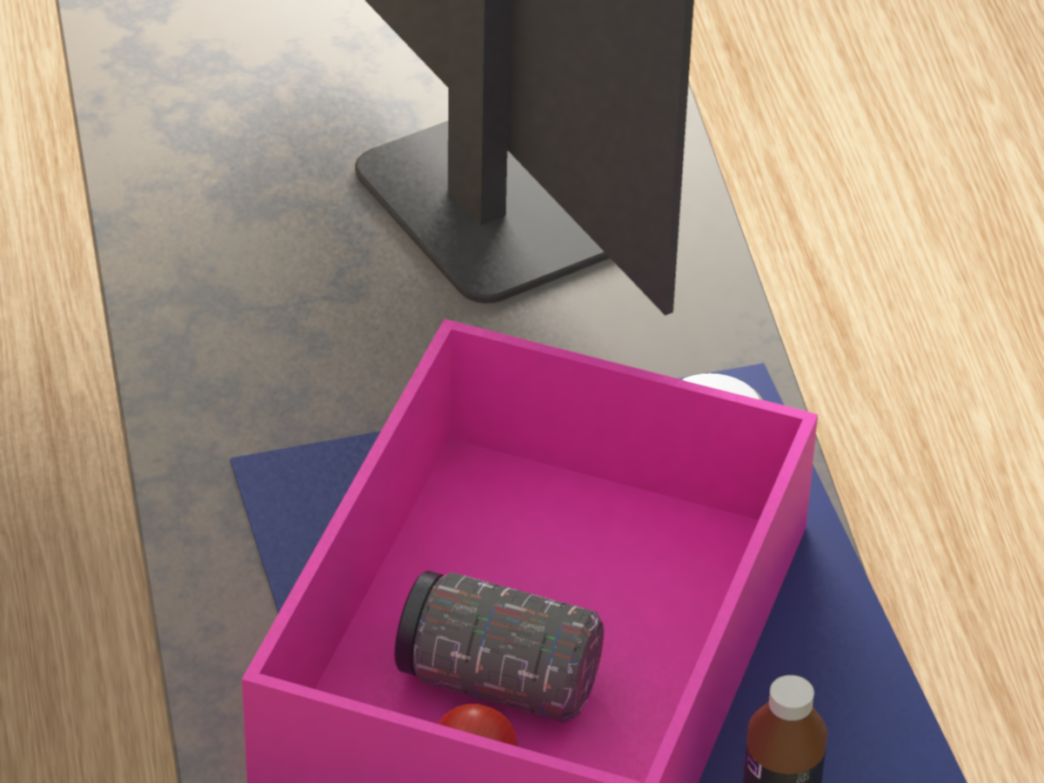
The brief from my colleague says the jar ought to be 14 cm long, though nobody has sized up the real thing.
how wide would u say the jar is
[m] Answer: 0.08
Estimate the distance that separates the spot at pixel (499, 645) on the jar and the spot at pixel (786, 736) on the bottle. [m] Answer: 0.23
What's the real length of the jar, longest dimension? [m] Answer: 0.15
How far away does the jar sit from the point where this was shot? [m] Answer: 2.55
